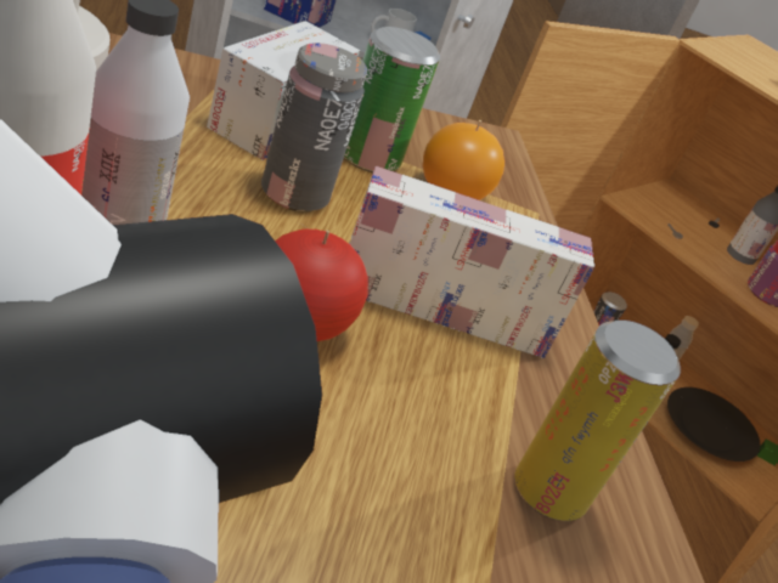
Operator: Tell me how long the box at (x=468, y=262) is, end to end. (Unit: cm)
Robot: I'd say 17.5 cm.
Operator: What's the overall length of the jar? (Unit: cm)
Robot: About 13.8 cm, I think.
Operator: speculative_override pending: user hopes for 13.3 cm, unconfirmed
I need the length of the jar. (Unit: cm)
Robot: It measures roughly 13.8 cm.
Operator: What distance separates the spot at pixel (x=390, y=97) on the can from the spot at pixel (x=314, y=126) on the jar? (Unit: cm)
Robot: I'd say 12.1 cm.
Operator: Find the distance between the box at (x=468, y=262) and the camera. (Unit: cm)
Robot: It's about 67.4 cm away.
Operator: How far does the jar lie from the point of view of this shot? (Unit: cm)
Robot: Estimated at 71.9 cm.
